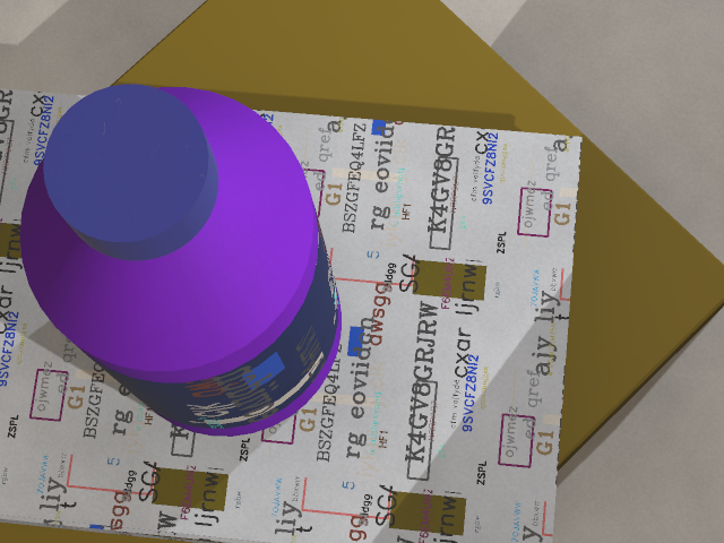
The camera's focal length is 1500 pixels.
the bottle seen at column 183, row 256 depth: 284 mm
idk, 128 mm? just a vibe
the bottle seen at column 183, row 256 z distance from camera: 284 mm
